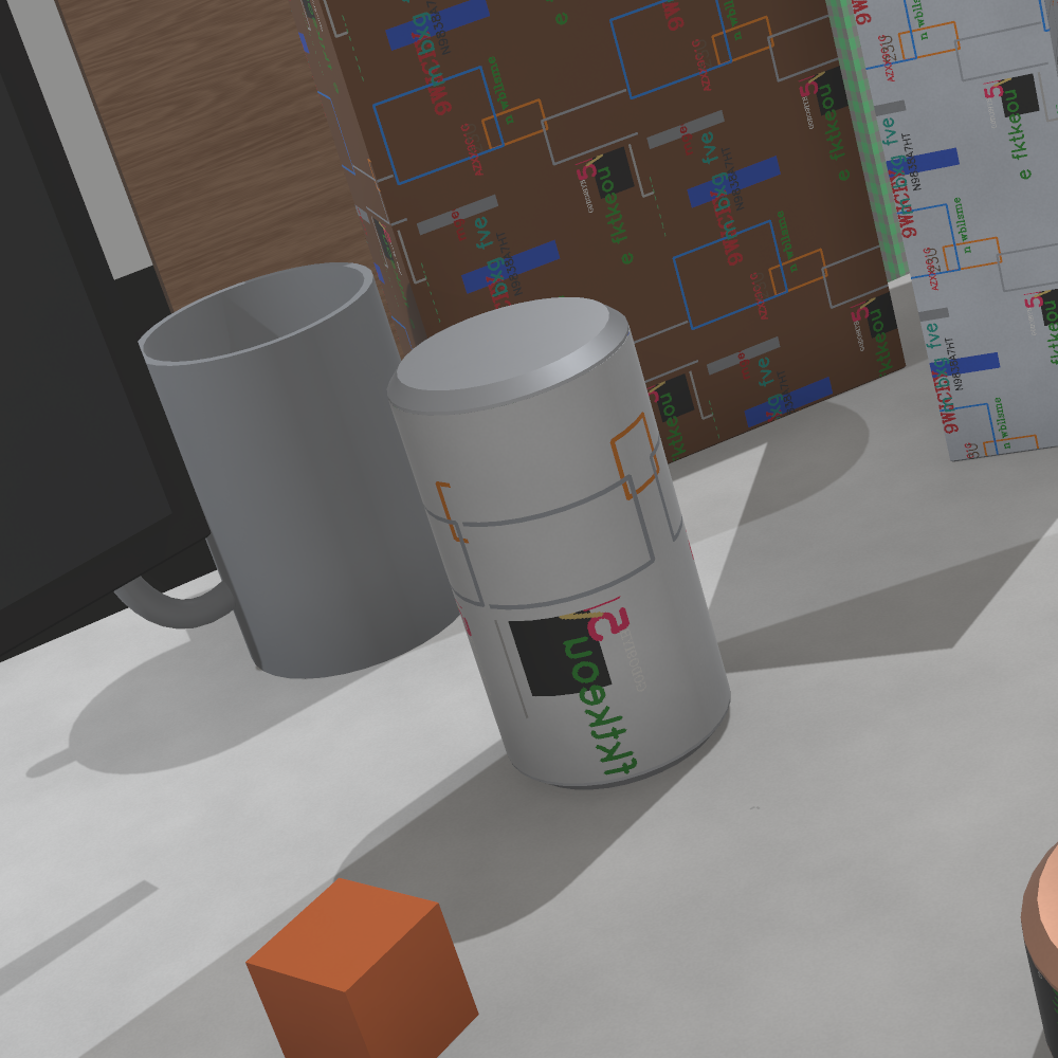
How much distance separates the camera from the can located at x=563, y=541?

Around 527 mm.

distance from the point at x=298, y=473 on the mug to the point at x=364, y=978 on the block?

220 mm or so.

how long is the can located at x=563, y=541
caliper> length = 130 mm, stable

130 mm.

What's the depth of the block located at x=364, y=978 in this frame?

Depth: 447 mm.

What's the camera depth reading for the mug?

It's 625 mm away.

